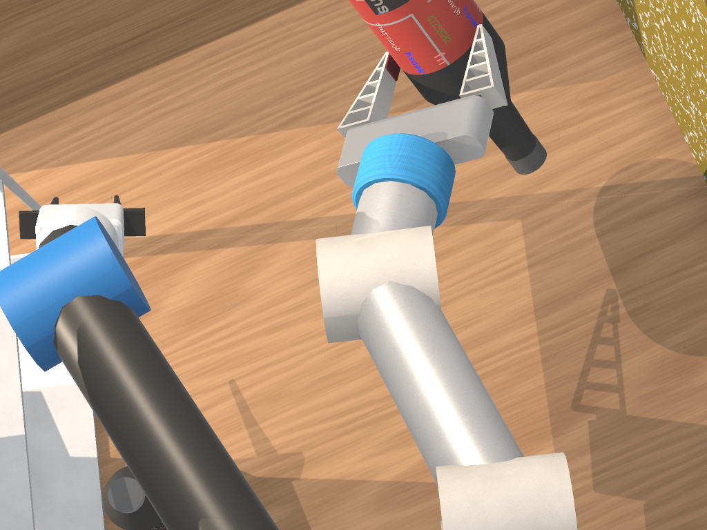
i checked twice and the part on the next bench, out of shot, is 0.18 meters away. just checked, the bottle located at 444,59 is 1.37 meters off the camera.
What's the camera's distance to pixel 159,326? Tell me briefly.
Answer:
1.75 meters from the camera.
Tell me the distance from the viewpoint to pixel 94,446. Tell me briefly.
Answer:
The depth is 1.73 meters.
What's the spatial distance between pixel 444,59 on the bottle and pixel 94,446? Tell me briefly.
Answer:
It comes to 0.58 meters.
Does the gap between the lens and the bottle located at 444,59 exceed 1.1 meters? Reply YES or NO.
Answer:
YES
